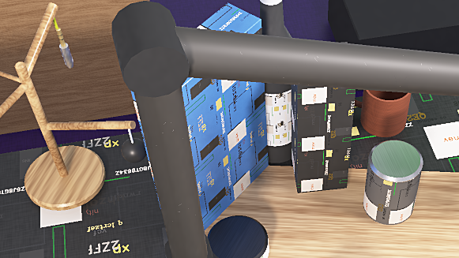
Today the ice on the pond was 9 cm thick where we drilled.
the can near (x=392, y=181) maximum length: 12 cm.
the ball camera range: 98 cm.
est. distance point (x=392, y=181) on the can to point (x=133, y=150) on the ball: 35 cm.
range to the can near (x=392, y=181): 99 cm.
